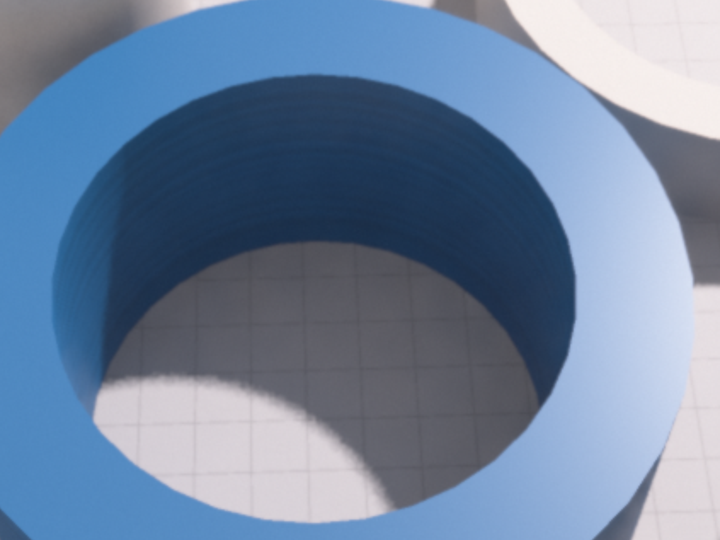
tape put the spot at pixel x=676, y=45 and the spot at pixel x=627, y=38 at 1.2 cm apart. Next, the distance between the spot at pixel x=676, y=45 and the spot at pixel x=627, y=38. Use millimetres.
I get 12 mm.

